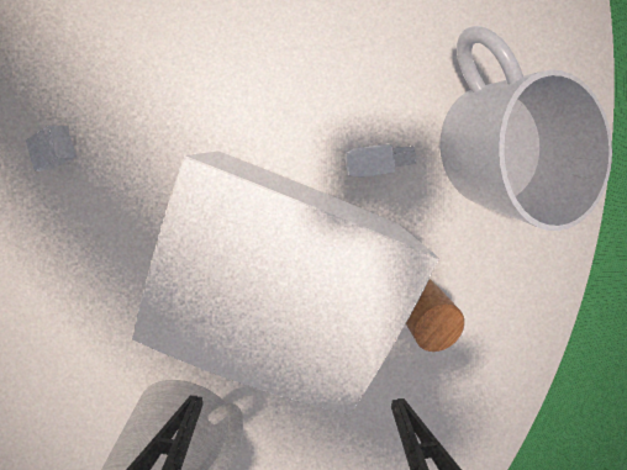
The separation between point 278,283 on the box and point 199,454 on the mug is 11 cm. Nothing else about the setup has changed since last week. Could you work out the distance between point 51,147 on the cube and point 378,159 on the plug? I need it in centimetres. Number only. 16.4
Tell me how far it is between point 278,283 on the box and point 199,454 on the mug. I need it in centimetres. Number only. 11
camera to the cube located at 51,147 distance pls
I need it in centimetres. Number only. 14.6
